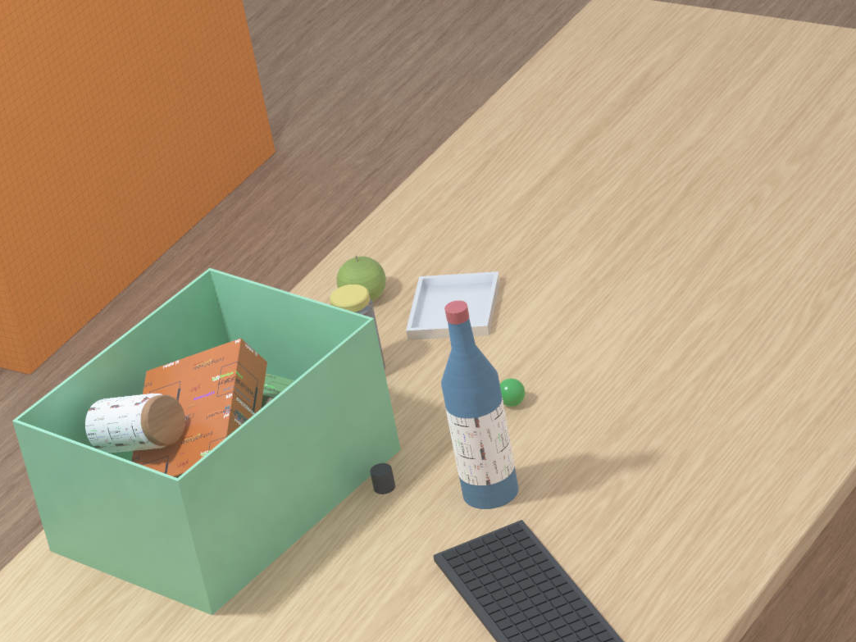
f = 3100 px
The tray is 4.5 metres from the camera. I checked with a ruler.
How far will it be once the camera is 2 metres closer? 2.5 metres.
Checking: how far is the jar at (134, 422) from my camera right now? 4 metres.
